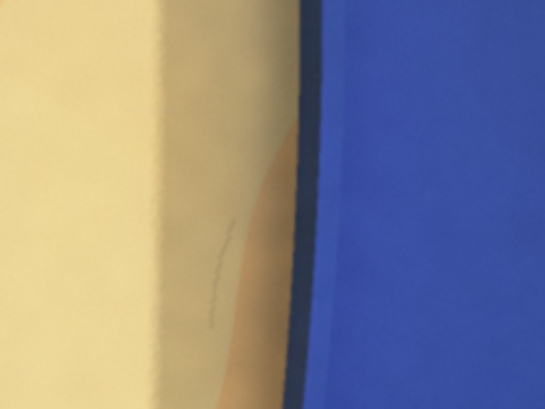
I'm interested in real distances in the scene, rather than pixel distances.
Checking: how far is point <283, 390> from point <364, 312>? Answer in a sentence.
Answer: A string stretched from point <283, 390> to point <364, 312> would measure 2.2 cm.
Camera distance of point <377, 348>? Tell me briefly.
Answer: Point <377, 348> sits 15.1 cm from the camera.
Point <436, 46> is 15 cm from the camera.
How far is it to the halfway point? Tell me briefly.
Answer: It works out to 7.5 cm.
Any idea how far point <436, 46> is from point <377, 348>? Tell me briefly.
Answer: The straight-line distance between point <436, 46> and point <377, 348> is 6.1 cm.
